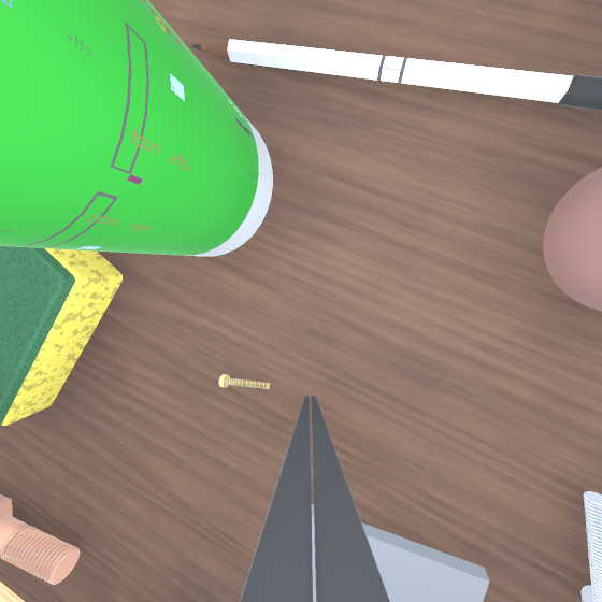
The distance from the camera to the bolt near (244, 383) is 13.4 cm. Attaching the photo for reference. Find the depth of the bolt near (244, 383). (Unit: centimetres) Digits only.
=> 13.4
